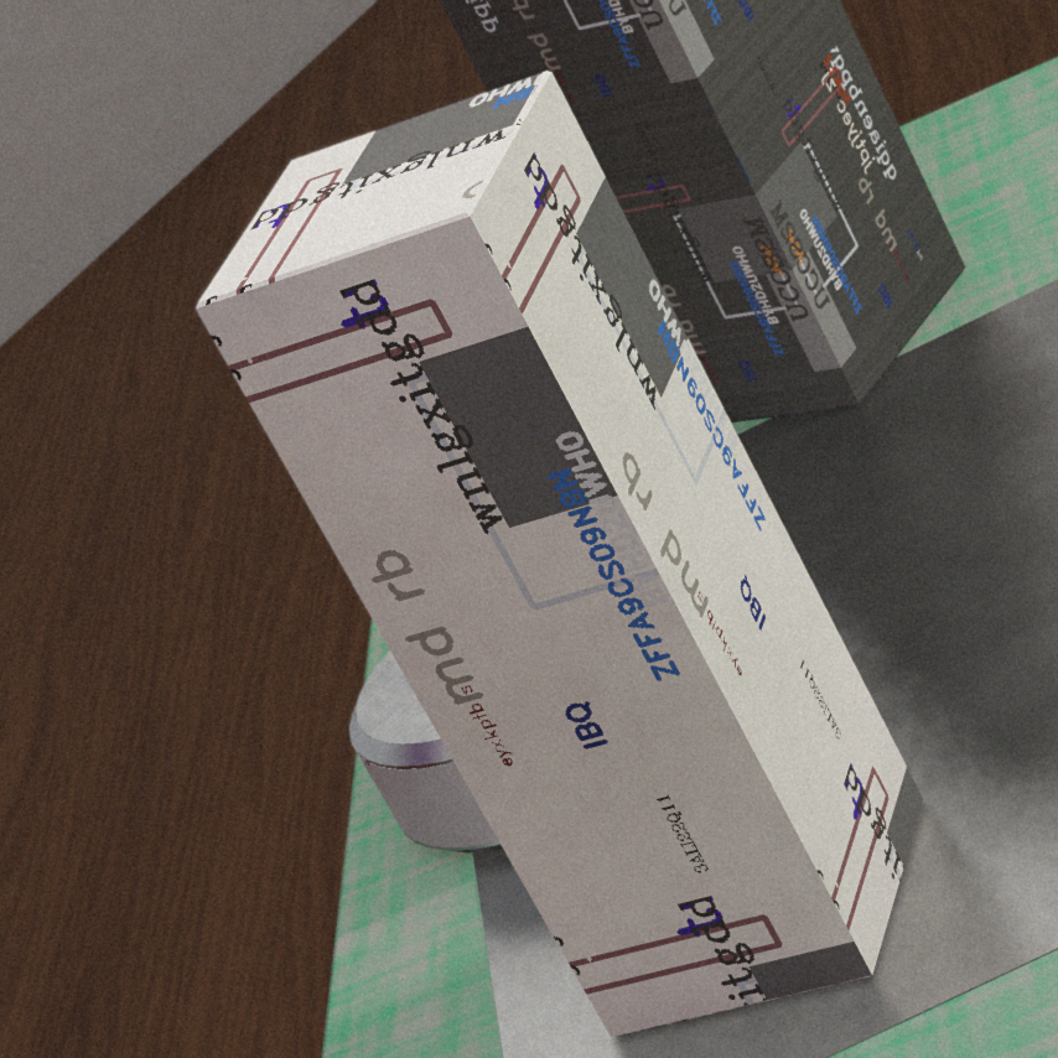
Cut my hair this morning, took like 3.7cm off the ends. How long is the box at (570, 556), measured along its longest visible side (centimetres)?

21

